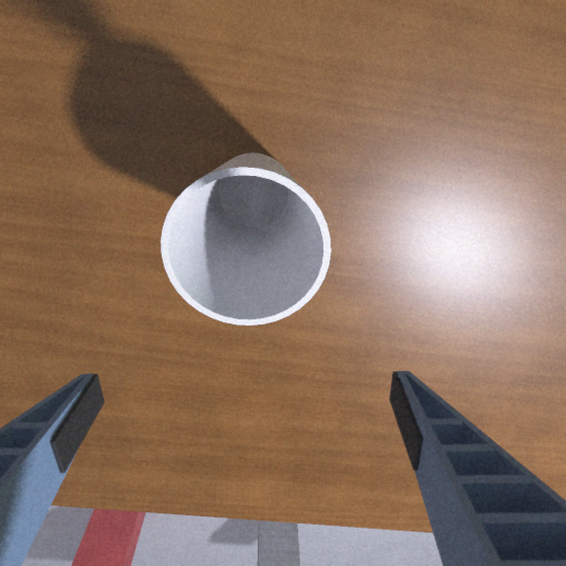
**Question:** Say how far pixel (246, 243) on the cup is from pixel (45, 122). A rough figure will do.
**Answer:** They're about 5 in apart.

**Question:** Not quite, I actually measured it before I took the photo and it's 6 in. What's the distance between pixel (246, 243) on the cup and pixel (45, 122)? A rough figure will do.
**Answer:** It comes to 6 in.

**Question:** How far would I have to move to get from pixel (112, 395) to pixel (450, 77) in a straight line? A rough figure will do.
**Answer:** Straight line: 14 in.

